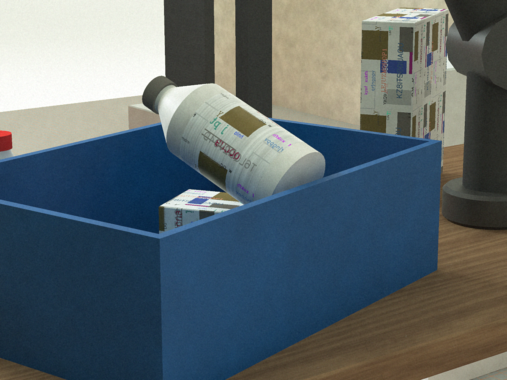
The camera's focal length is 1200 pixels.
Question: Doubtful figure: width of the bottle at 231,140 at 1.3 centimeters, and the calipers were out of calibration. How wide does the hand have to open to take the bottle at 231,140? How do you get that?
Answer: Depth ~ 95.9 cm
Edges: (204, 176), (251, 107)
Apparent size = sqrt((251 - 204)**2 + (176 - 107)**2) = 83 px
Physical size = depth * apparent size / focal length = 95.9 * 83 / 1200 = 6.6 cm
